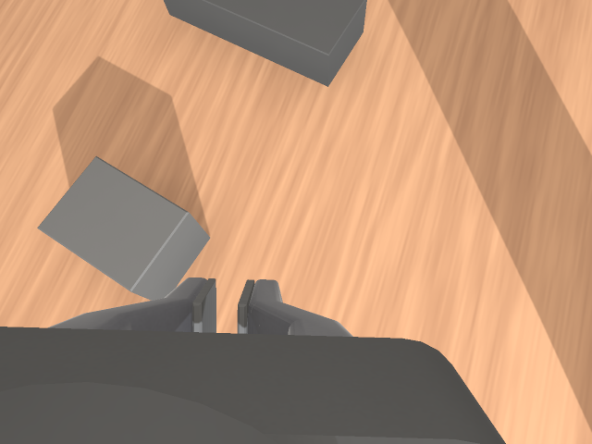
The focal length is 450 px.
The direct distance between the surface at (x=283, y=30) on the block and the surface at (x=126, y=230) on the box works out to 15.2 cm.
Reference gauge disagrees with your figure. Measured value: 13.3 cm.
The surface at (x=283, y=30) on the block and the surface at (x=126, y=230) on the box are 13.3 cm apart.
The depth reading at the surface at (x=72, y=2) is 28.8 cm.
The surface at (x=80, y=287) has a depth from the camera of 22.8 cm.
